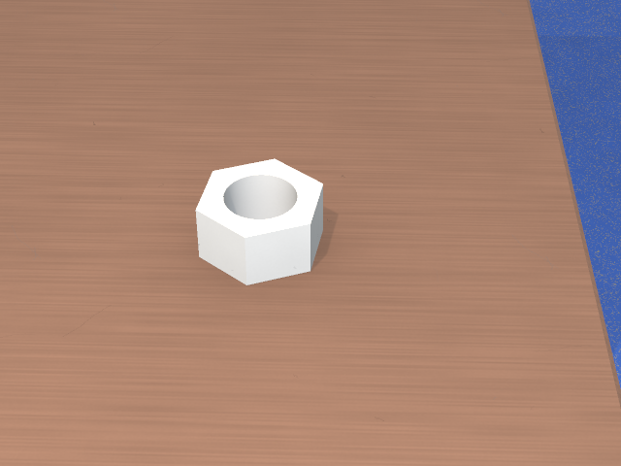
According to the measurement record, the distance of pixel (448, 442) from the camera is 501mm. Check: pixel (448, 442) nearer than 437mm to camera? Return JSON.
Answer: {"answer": false}
